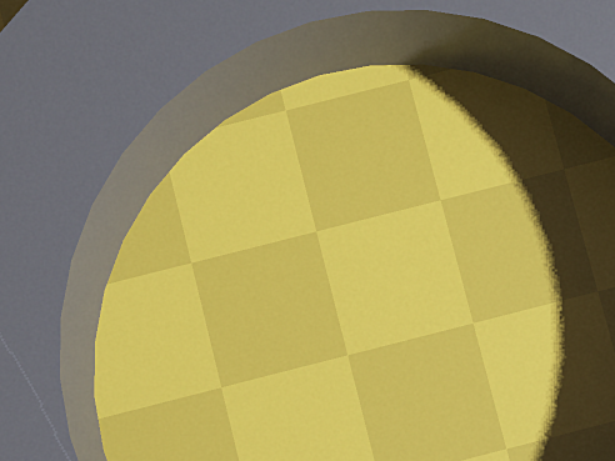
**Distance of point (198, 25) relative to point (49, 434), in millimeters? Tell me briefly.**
Close to 49 millimetres.

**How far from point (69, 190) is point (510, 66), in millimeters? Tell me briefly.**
About 56 millimetres apart.

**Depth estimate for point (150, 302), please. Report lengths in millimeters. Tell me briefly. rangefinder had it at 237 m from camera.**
That 237 m doesn't fit this picture. I'd estimate 237 millimetres.

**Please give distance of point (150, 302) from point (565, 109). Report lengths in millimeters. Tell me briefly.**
Close to 57 millimetres.

